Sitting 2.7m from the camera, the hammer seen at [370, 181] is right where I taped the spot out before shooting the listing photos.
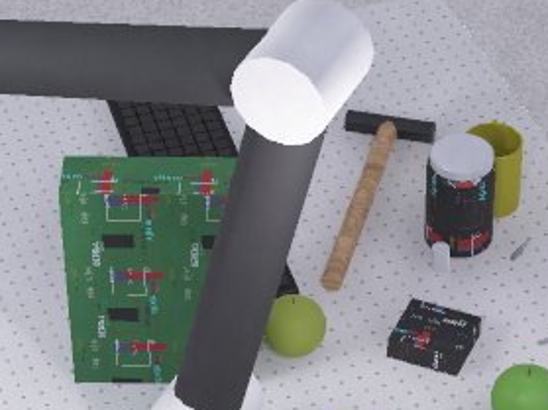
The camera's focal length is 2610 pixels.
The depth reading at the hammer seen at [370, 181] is 2.7m.
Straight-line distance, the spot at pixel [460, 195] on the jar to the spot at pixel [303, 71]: 0.63m.
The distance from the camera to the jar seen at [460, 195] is 2.58m.
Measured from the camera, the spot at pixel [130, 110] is 2.81m away.
